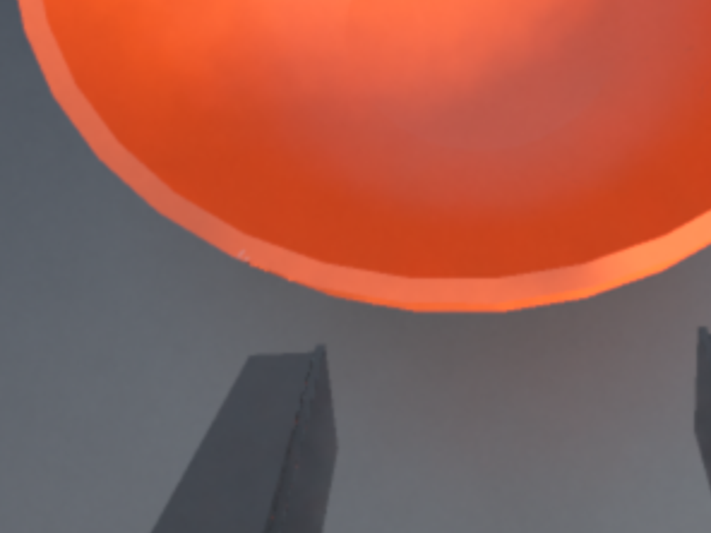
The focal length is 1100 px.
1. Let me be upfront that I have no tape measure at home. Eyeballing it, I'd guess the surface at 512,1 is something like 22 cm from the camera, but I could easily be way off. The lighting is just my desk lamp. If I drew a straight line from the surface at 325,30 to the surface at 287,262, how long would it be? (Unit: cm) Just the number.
7.3
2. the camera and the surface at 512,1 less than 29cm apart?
Yes
